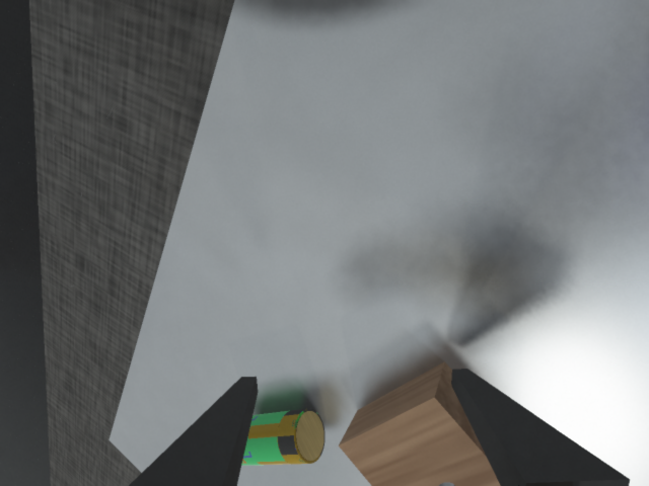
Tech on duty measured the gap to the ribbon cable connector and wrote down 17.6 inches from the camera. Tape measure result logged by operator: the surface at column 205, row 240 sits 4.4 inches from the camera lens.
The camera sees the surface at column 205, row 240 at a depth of 4.4 inches.
